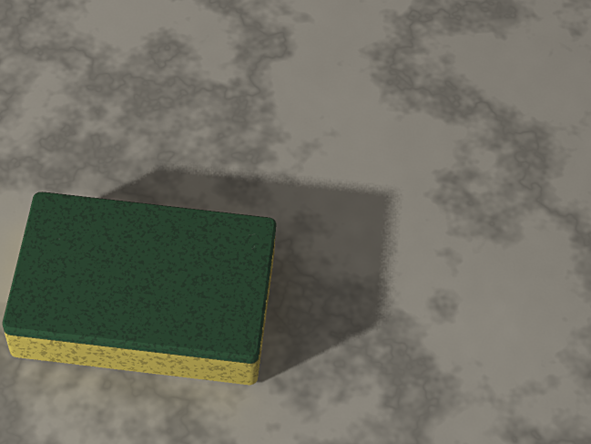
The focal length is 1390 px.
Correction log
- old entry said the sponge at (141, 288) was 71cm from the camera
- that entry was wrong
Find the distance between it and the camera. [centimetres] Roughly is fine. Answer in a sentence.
The scene depth at the sponge at (141, 288) is 54cm.

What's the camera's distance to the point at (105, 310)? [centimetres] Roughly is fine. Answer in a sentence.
The distance between the lens and the point at (105, 310) is 53cm.

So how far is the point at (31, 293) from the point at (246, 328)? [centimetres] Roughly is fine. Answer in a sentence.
A string stretched from the point at (31, 293) to the point at (246, 328) would measure 8cm.

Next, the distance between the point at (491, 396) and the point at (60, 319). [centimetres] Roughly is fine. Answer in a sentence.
Taking depth into account, the point at (491, 396) and the point at (60, 319) are 17cm apart.

